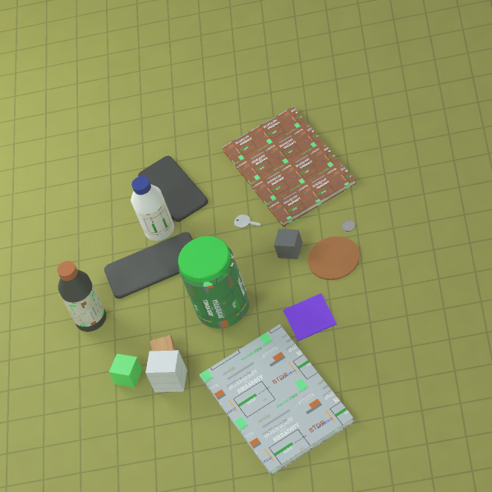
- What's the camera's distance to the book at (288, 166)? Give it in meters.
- The book at (288, 166) sits about 3.06 metres away.
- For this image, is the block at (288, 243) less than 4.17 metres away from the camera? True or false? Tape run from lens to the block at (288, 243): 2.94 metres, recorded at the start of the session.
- true
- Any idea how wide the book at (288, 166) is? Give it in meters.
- 0.15 metres wide.
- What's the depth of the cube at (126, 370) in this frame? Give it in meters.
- The camera is 2.84 metres from the cube at (126, 370).
